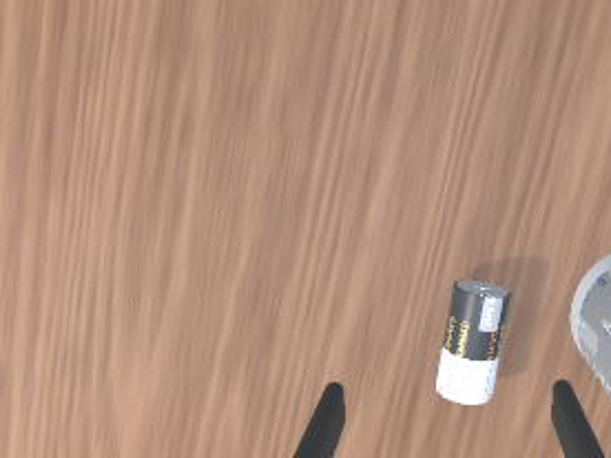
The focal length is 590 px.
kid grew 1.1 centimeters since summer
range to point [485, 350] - 24.2 centimeters
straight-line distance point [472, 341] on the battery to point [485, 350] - 0.7 centimeters
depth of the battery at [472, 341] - 24.2 centimeters
